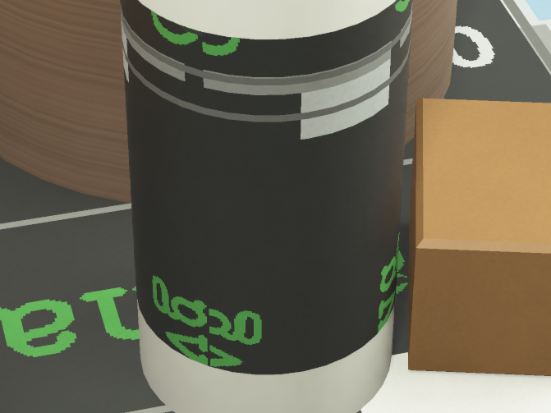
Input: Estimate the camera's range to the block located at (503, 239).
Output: ~316 mm.
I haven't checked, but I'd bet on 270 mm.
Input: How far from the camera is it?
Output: ~316 mm.
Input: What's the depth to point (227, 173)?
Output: ~288 mm.
